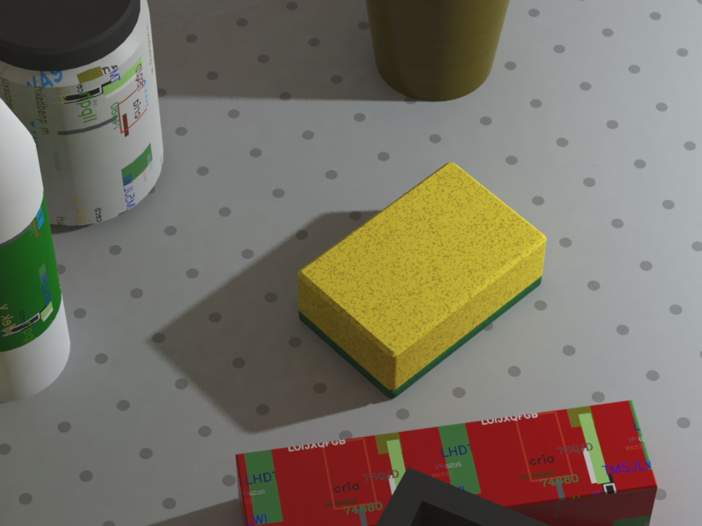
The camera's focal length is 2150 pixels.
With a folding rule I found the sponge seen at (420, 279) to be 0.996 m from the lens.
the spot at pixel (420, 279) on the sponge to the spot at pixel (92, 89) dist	0.174 m.
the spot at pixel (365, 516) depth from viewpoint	0.918 m.
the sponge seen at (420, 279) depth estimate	0.996 m.
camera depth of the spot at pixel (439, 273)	0.998 m.
